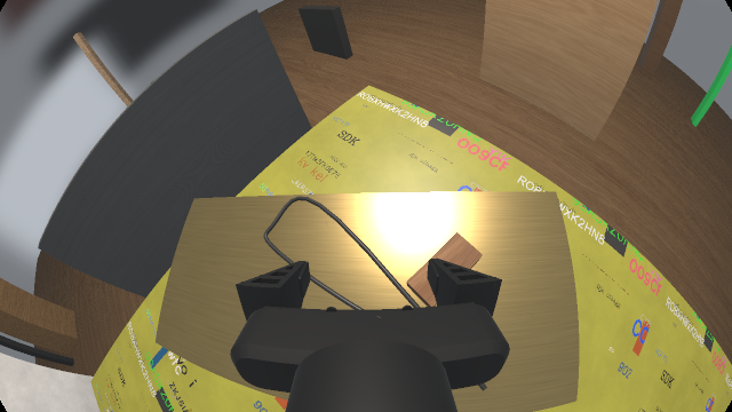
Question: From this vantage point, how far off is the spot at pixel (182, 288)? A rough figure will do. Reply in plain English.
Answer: Maybe 24cm.

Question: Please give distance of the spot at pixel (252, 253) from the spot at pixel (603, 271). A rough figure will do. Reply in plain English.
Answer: Estimated: 36cm.

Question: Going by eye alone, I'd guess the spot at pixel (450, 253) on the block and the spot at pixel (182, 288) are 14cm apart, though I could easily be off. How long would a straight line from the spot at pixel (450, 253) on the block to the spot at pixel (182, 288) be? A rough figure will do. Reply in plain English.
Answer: About 30cm.

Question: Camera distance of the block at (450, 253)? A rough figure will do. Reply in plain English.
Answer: Close to 20cm.

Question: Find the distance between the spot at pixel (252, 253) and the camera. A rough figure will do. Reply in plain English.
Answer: Roughly 25cm from the viewpoint.

